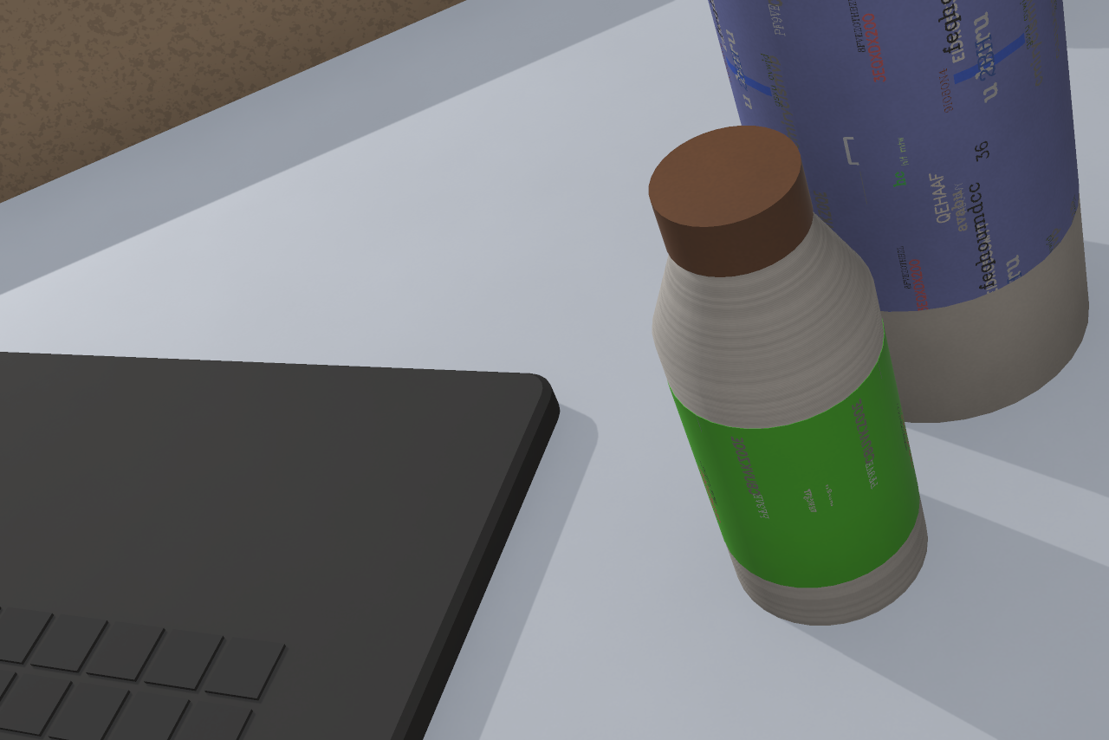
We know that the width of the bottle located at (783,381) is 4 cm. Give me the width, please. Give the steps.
Physical size ≈ 4.0 cm (as stated)
Answer: 4.0 cm
